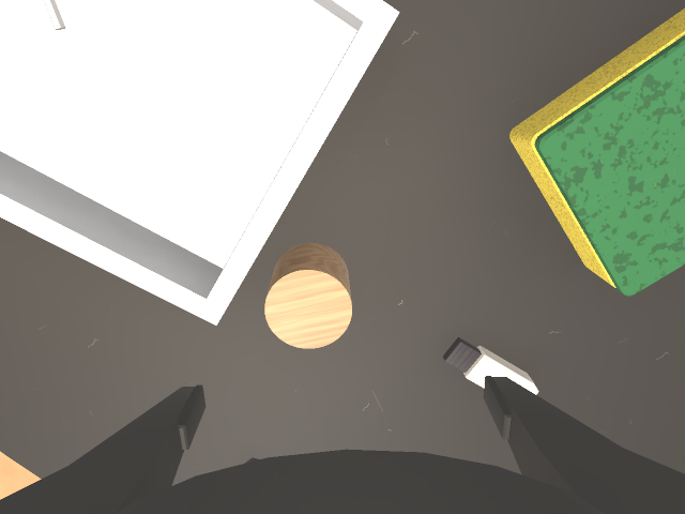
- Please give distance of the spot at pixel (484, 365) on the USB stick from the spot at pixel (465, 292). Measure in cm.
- roughly 3.4 centimetres
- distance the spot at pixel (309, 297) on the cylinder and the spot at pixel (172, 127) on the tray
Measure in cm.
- That's roughly 8.2 centimetres.
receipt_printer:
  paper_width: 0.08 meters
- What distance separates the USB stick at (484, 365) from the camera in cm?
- It's roughly 21.8 centimetres from the lens.
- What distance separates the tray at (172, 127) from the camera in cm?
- Maybe 18.6 centimetres.
